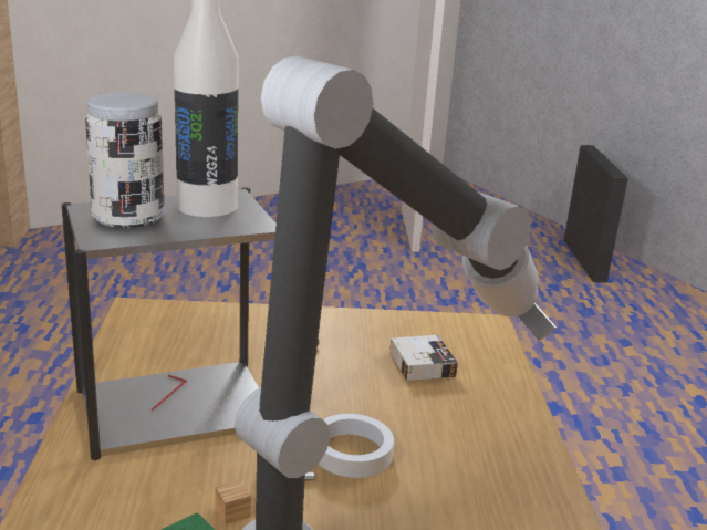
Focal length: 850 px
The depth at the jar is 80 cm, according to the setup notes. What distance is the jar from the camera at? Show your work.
Depth = 80.0 cm (as stated)
Answer: 80.0 cm
